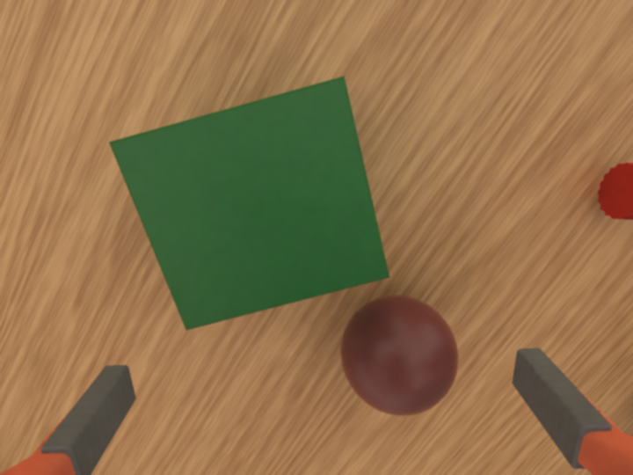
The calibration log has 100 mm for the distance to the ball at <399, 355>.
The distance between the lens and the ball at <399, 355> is 100 mm.
